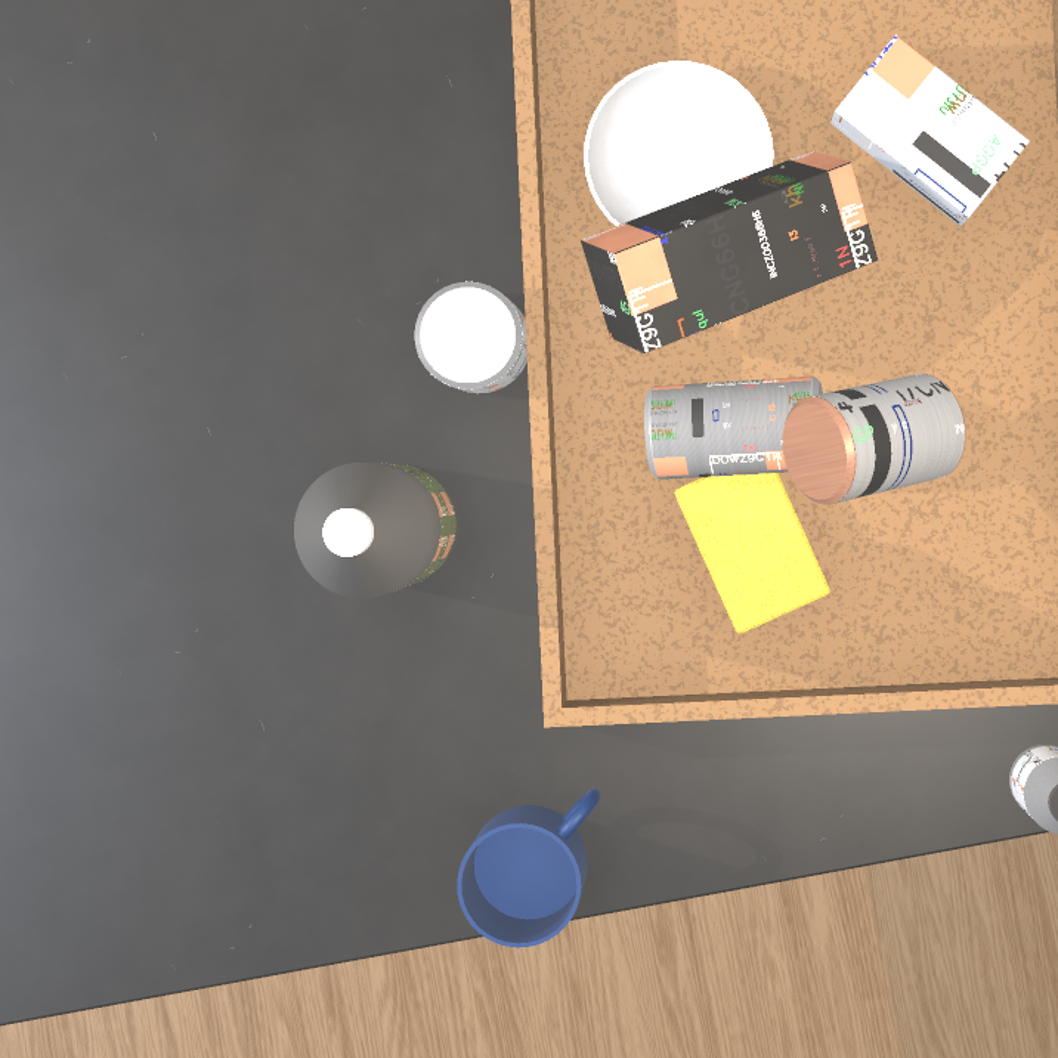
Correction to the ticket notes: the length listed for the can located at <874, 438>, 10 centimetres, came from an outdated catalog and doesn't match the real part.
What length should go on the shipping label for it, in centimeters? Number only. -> 13
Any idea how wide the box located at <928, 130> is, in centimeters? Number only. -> 8
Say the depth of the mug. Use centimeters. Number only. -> 211
